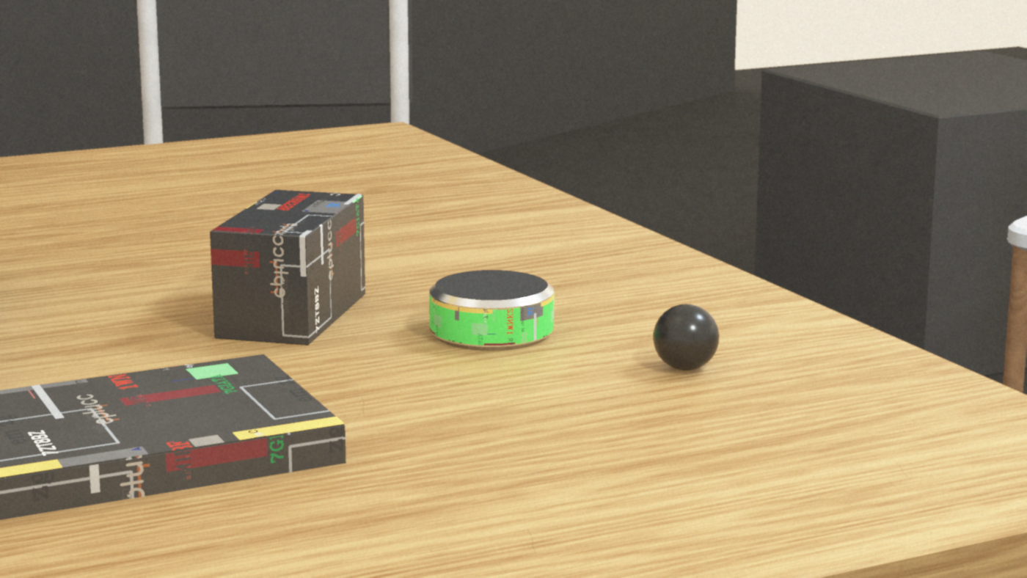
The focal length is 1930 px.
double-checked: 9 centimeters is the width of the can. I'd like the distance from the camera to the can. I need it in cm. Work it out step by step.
Actual span = 9.0 cm (as stated)
Edges: (429, 310), (553, 310)
Span in pixels = 553 - 429 = 124 px
Distance = focal length * actual span / span in pixels = 1930 * 9.0 / 124 = 140.1 cm
